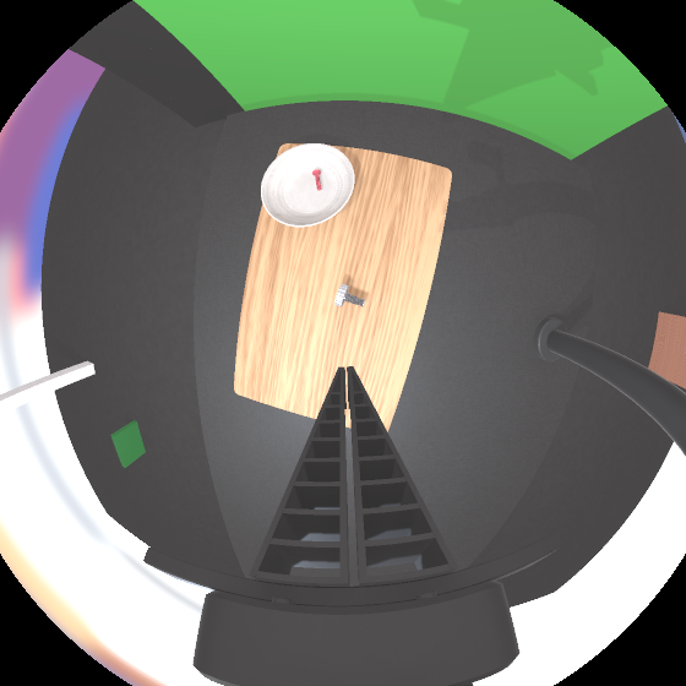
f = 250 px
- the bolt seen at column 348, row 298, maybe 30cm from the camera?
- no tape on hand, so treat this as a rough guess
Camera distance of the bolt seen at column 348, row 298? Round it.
Somewhere near 42cm.

